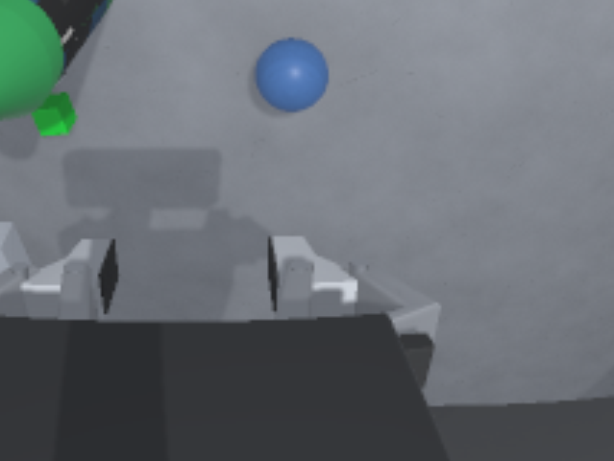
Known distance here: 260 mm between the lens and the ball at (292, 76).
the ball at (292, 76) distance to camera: 260 mm
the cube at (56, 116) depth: 296 mm
